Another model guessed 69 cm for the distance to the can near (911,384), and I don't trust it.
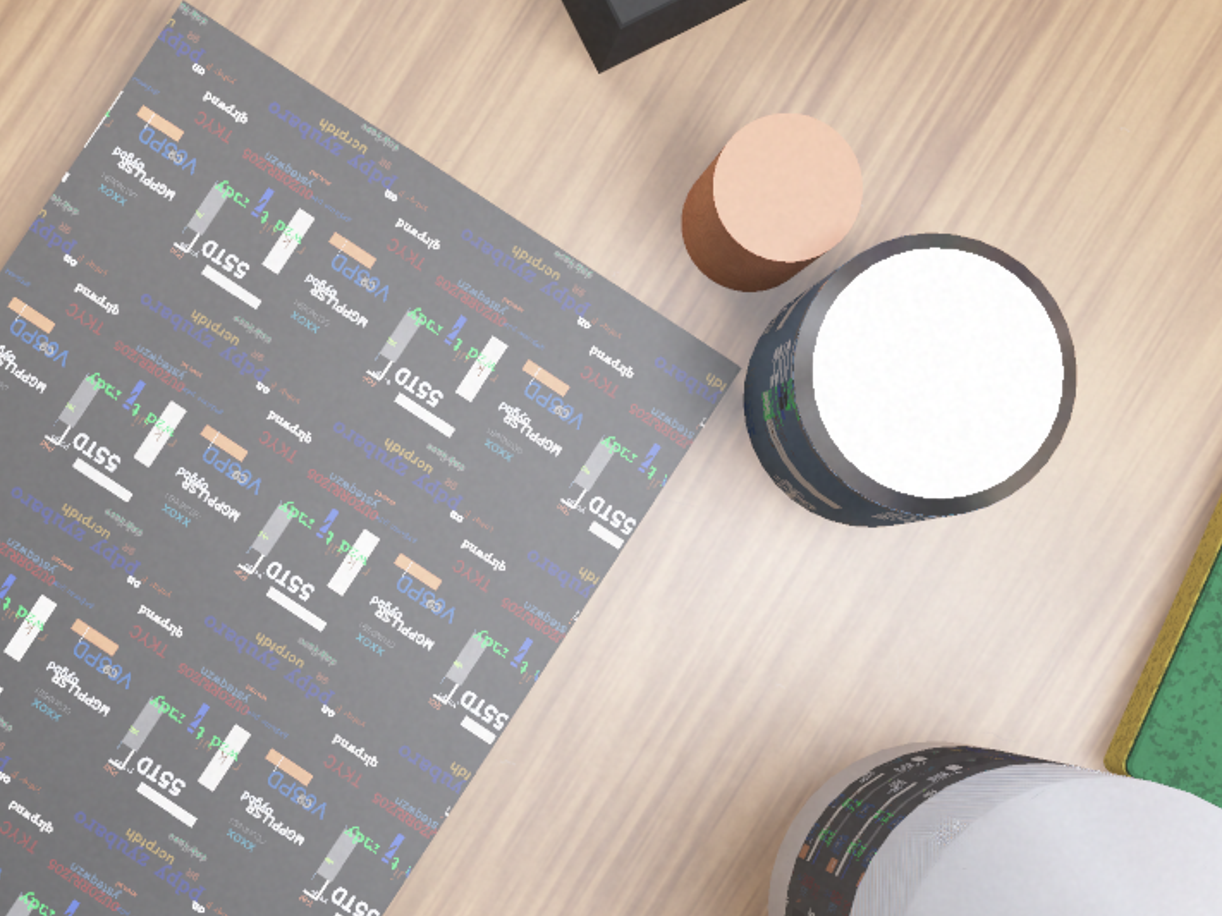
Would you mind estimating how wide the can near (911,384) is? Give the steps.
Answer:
Distance: about 91.4 cm
Endpoints: (885, 240), (932, 518)
Span in the image = sqrt((932 - 885)^2 + (518 - 240)^2) = 282 px
Focal length: about 3940 px
Real span = distance * span in the image / focal length = 91.4 * 282 / 3940 = 6.5 cm
